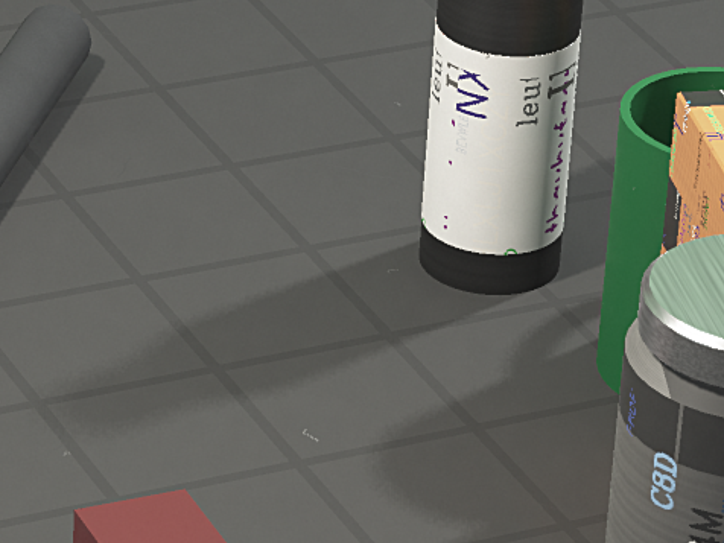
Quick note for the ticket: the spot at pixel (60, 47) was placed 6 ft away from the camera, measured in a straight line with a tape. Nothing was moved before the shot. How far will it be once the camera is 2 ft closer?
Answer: It works out to 4 ft.
